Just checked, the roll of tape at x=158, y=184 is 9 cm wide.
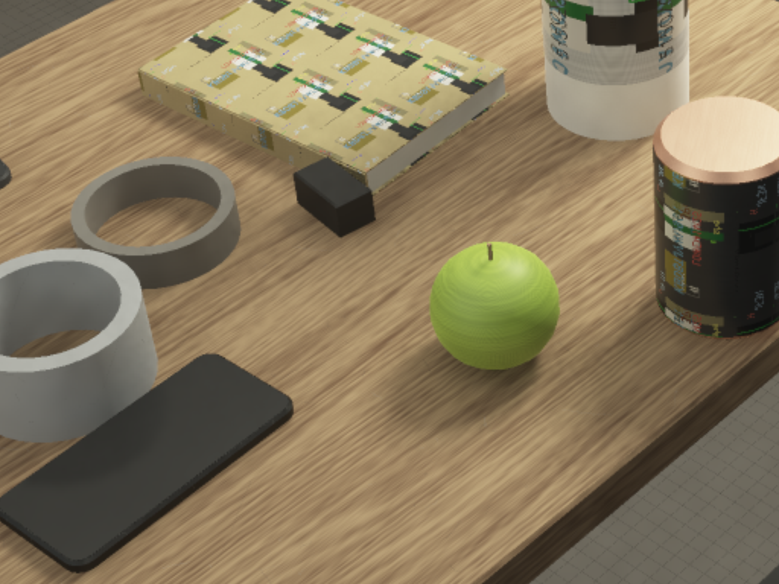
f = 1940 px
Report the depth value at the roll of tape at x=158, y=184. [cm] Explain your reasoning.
Actual size = 9.0 cm, as given
Opposite edges: (76, 242), (237, 202)
Apparent size = sqrt((237 - 76)**2 + (242 - 202)**2) = 166 px
Distance = focal length * actual size / apparent size = 1940 * 9.0 / 166 = 105.2 cm
